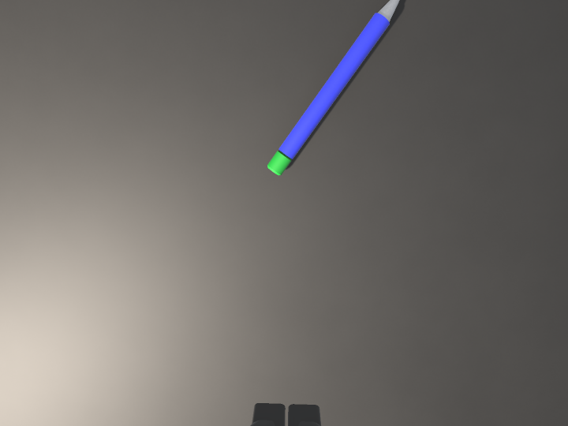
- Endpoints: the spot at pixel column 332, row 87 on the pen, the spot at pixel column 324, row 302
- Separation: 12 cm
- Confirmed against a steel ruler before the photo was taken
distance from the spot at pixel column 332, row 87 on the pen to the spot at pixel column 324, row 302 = 12 cm
